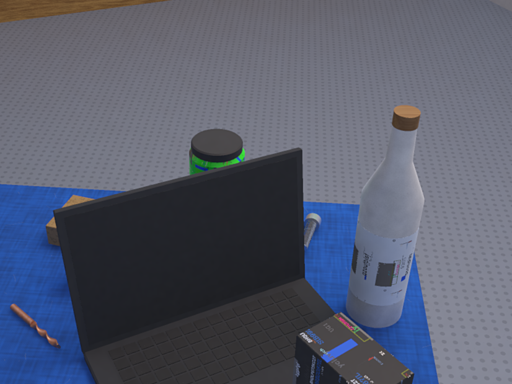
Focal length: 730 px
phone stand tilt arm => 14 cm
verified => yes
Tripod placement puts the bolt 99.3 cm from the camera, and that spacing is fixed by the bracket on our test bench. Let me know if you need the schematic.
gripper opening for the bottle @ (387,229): 6.6 cm.
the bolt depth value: 99.3 cm.
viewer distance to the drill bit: 84.2 cm.
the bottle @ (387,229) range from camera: 78.1 cm.
